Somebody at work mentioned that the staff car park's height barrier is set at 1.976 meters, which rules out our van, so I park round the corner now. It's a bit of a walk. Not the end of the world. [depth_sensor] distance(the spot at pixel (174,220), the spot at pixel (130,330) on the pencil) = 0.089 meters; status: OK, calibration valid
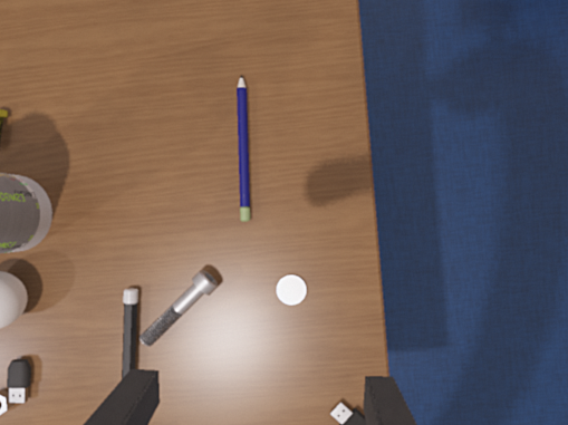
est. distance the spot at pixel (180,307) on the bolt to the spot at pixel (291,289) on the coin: 0.083 meters.
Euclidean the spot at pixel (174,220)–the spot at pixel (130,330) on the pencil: 0.089 meters.
